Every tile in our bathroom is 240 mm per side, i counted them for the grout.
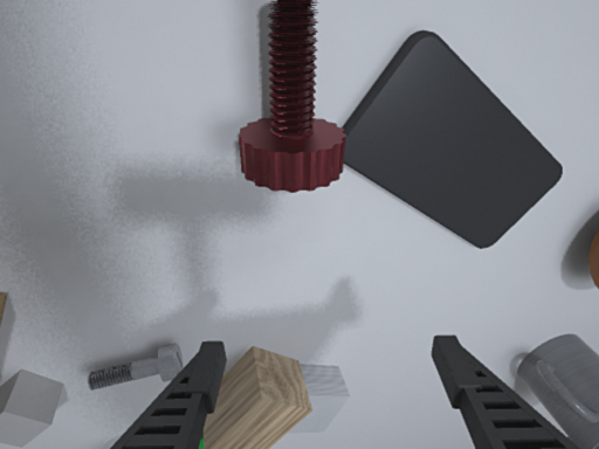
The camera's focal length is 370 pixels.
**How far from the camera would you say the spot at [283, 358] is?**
288 mm

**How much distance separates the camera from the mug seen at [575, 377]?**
355 mm

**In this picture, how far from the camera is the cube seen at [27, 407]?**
221 mm

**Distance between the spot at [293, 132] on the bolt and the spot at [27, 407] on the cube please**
229 mm

